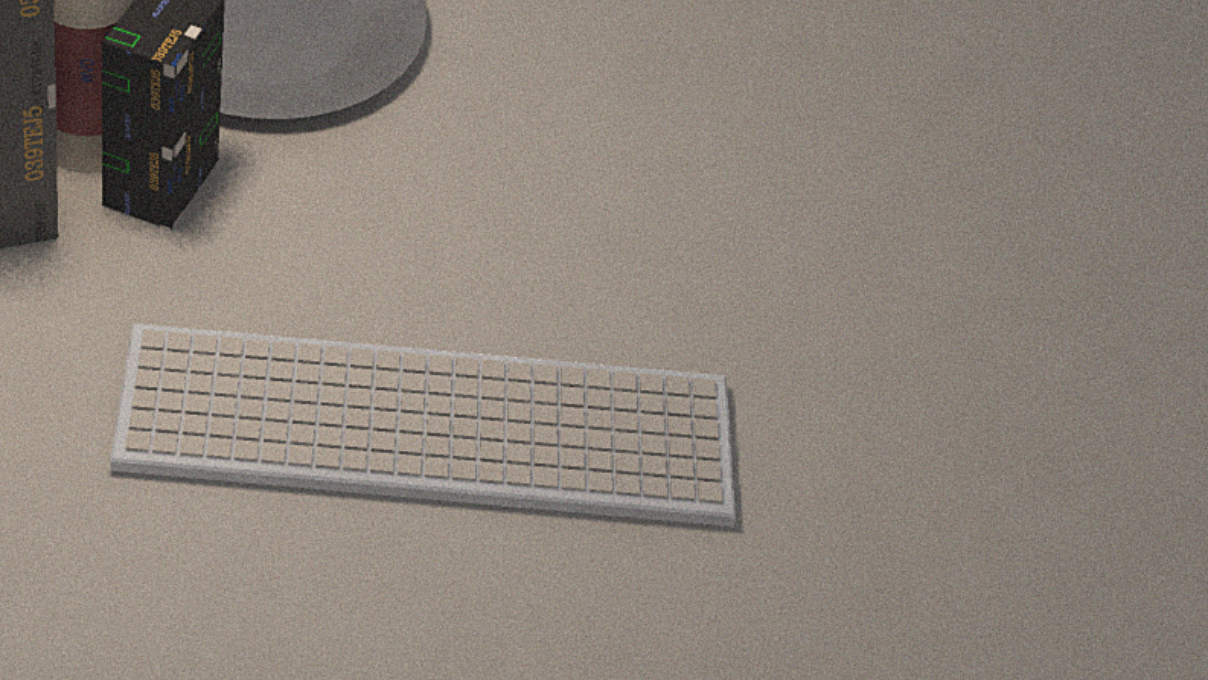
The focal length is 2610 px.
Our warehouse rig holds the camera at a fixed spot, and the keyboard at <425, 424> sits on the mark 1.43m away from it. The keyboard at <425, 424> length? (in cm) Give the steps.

Distance ~ 143.0 cm (given)
Edge pixels: (120, 396), (730, 451)
Apparent size = sqrt((730 - 120)**2 + (451 - 396)**2) = 612 px
Actual size = distance * apparent size / focal length = 143.0 * 612 / 2610 = 33.5 cm
